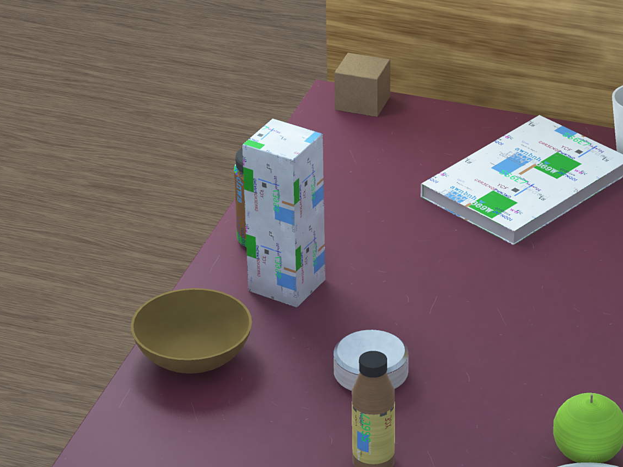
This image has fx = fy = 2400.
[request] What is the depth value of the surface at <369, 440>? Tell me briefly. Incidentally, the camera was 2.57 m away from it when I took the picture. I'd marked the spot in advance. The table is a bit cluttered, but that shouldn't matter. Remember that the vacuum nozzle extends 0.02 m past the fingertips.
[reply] It's 2.57 m away.
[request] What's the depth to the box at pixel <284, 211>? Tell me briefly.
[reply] Depth: 2.78 m.
